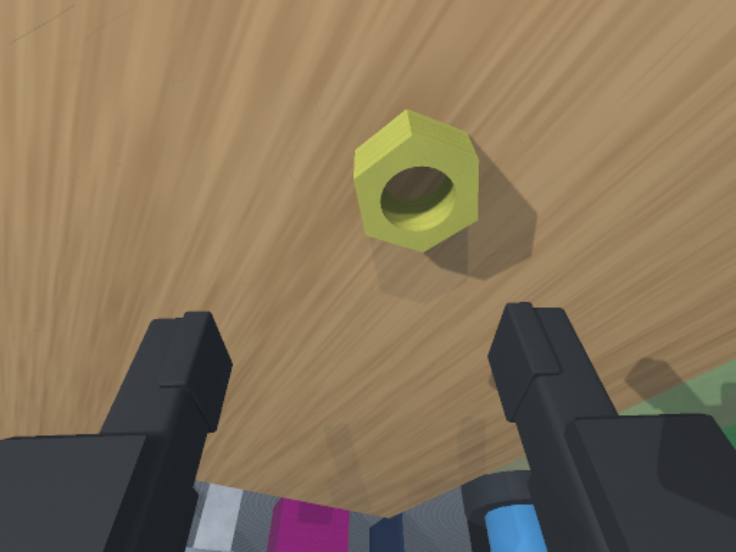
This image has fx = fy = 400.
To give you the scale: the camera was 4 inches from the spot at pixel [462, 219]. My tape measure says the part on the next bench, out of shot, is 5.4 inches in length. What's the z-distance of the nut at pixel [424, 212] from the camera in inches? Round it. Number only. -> 4
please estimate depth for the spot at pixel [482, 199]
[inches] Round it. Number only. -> 5
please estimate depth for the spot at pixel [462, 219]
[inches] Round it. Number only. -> 4
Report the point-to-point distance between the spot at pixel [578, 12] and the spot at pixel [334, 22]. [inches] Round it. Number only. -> 2
